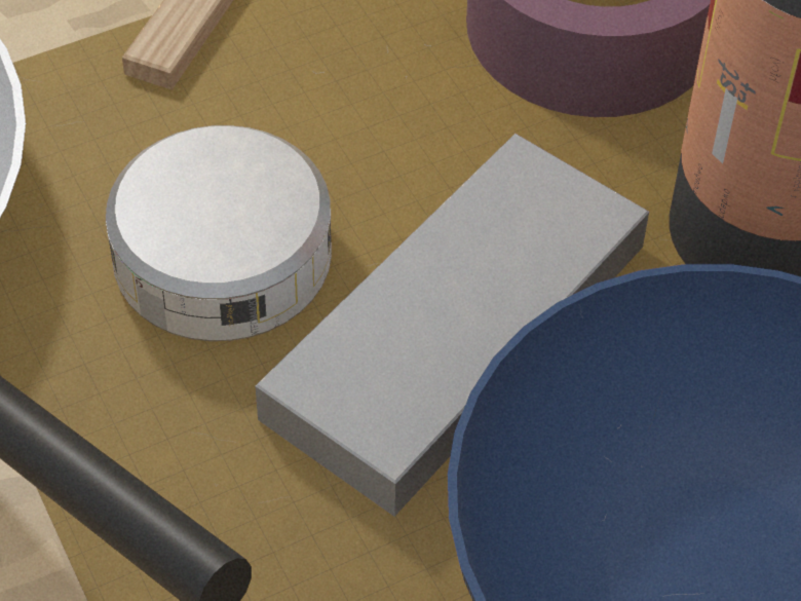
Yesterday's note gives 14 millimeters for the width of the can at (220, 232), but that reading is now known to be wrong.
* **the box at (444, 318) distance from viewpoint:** 693 millimeters
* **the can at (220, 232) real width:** 83 millimeters
